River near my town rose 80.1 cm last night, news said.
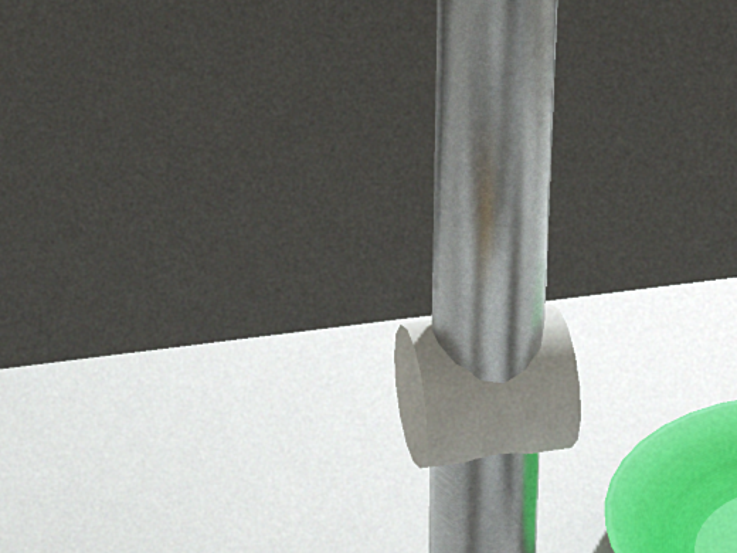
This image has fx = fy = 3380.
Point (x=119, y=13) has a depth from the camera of 349.9 cm.
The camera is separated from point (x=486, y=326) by 119.4 cm.
